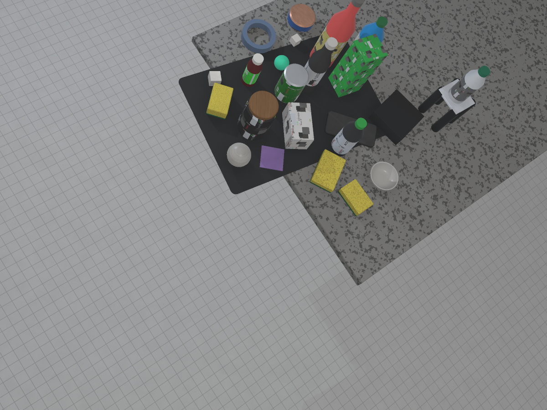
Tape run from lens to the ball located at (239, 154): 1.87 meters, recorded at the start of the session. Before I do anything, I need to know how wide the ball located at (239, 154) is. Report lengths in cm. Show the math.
Depth = 187.0 cm, as given
Edges: (227, 154), (250, 154)
Span in pixels = 250 - 227 = 23 px
Focal length ≈ 600 px
True span = depth × span in pixels / focal length = 187.0 × 23 / 600 = 7.2 cm
